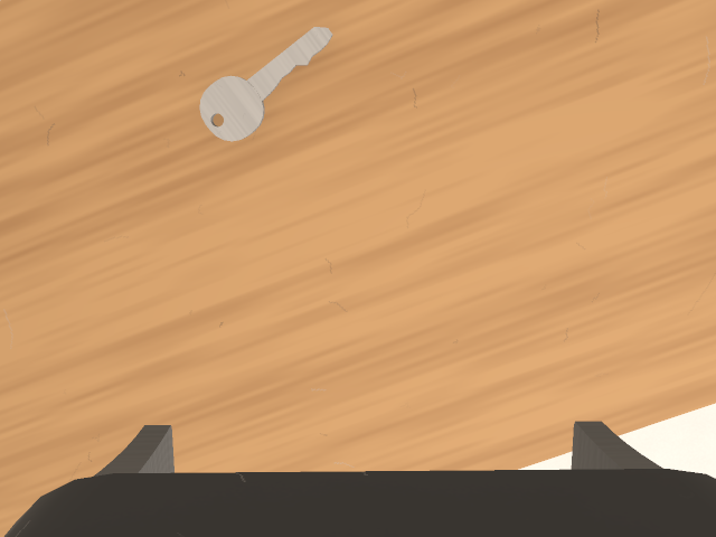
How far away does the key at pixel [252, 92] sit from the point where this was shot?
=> The depth is 211 mm.
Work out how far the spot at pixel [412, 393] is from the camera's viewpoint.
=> 237 mm from the camera.
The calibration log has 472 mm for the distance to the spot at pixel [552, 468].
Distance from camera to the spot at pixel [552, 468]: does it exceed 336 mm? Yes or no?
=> yes
